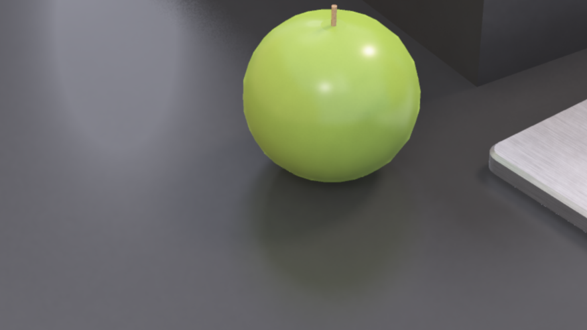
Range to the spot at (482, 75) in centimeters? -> about 105 cm
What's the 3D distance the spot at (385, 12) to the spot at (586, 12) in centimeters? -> about 10.9 cm
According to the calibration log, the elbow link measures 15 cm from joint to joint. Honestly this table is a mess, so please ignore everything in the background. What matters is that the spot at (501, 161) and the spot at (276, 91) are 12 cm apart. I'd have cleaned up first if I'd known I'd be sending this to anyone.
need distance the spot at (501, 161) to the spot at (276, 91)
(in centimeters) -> 12 cm
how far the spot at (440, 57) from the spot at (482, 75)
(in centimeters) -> about 3.3 cm
